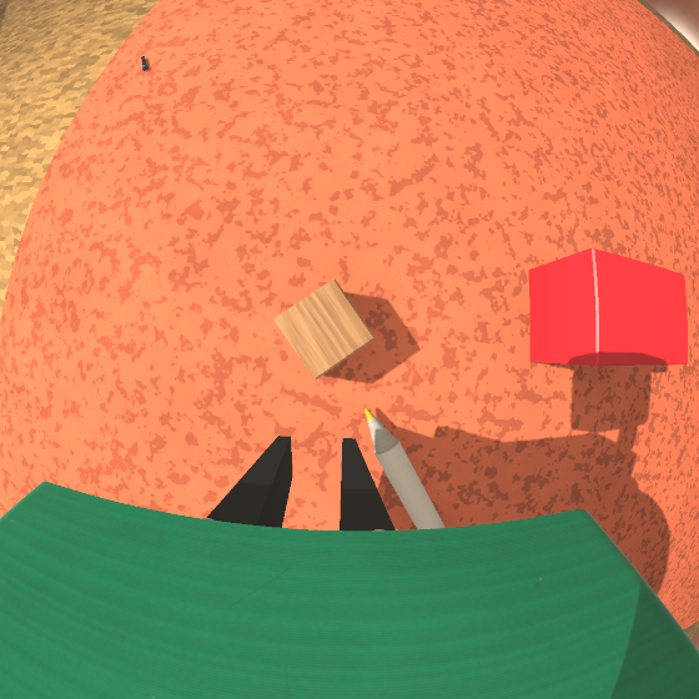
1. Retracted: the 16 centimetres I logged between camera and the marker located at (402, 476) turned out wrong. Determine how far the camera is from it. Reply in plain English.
Depth: 16.8 centimetres.
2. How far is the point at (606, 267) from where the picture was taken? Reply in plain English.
Depth: 13.3 centimetres.
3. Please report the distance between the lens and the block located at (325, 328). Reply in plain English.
It's roughly 14.7 centimetres from the lens.
